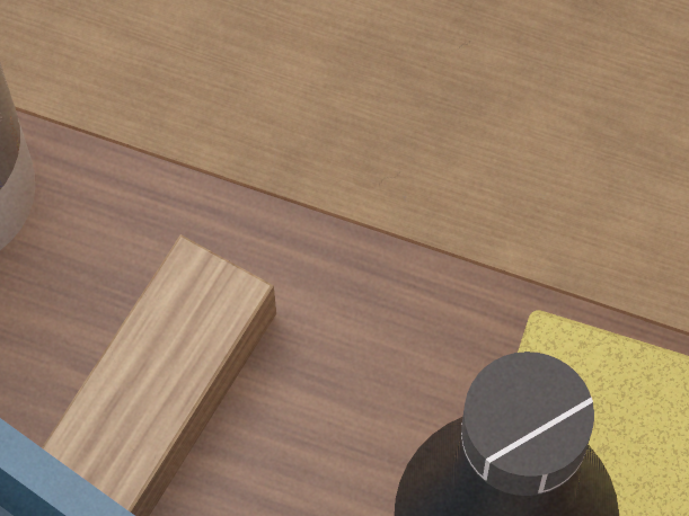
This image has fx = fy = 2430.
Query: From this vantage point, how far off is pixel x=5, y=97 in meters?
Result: 0.76m
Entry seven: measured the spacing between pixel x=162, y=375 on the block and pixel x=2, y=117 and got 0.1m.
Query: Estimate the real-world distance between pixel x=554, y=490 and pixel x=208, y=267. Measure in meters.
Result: 0.25m
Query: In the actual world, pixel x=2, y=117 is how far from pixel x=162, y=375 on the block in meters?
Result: 0.1m
